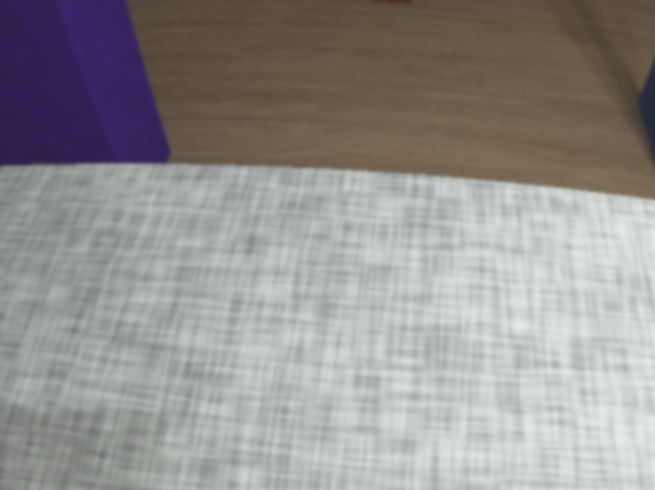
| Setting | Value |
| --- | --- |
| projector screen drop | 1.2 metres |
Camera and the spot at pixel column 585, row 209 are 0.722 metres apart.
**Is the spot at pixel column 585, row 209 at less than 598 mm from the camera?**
no

